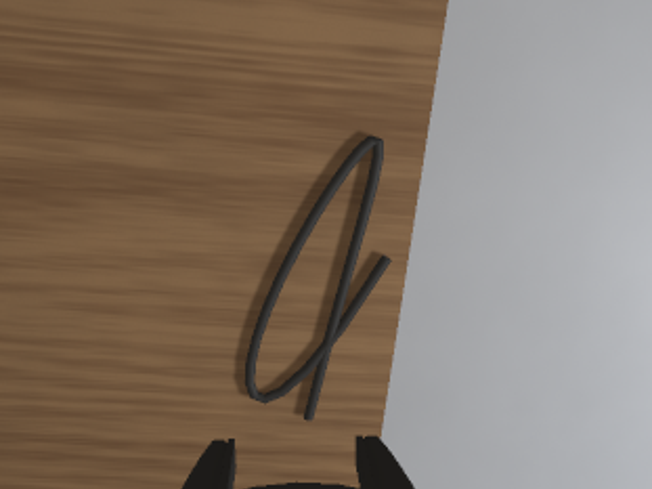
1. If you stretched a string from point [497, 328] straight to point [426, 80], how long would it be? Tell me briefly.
The straight-line distance between point [497, 328] and point [426, 80] is 0.122 metres.
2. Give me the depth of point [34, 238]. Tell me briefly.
The distance between the lens and point [34, 238] is 0.277 metres.
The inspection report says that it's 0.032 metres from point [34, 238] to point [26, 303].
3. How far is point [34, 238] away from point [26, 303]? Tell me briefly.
A string stretched from point [34, 238] to point [26, 303] would measure 0.032 metres.
